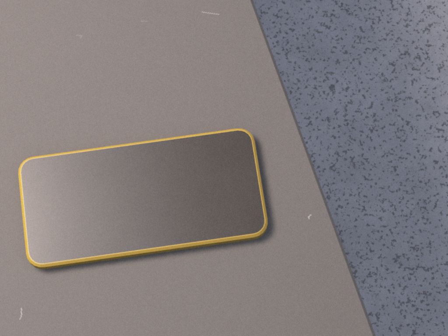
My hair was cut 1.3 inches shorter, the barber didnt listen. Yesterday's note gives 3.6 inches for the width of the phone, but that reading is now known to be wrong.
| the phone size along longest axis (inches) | 6 |
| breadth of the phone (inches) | 2.9 |
